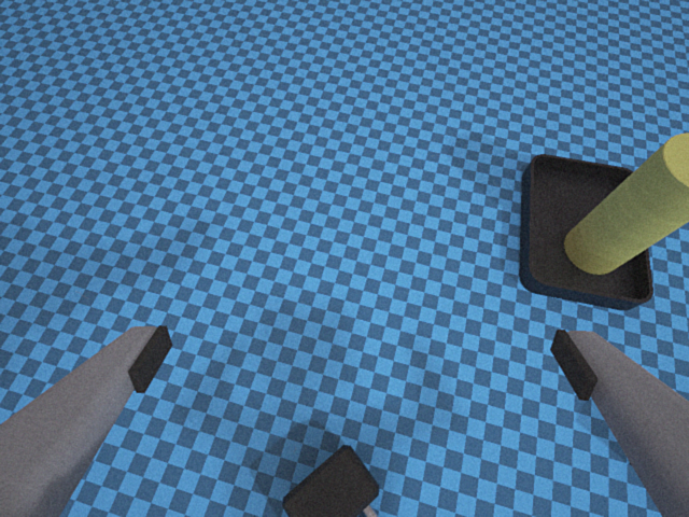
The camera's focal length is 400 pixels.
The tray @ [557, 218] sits 27cm from the camera.
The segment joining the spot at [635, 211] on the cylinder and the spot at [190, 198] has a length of 27cm.
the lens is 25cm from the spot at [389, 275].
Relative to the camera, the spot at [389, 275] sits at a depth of 25cm.
